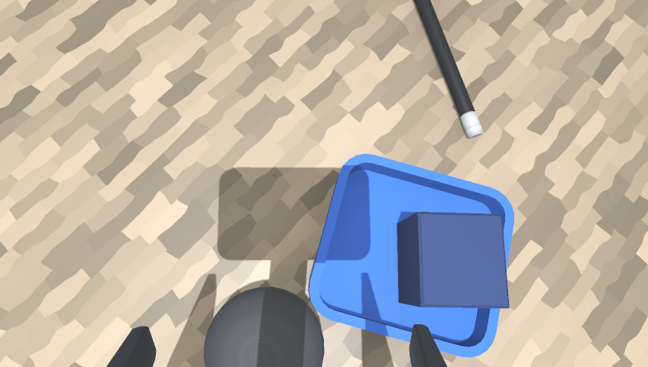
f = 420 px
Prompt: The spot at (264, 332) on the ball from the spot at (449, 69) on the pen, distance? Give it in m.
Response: about 0.19 meters

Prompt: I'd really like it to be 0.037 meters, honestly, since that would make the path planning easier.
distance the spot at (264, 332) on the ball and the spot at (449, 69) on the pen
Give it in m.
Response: about 0.19 meters

